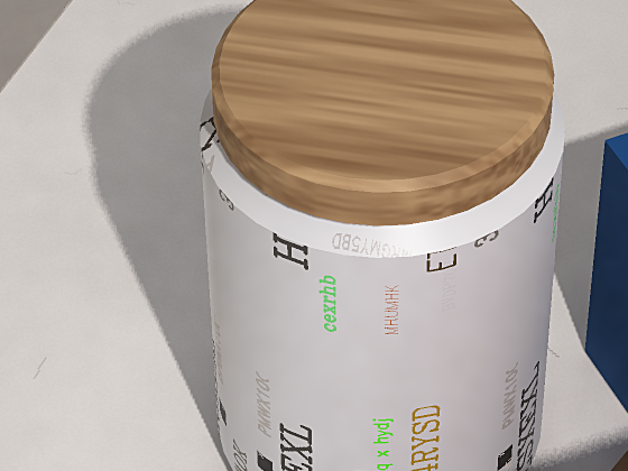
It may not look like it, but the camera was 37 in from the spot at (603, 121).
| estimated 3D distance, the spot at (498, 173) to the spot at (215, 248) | 4 in |
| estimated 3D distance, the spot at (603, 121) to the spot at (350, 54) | 9 in |
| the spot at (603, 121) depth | 37 in |
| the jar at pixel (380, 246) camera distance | 28 in |
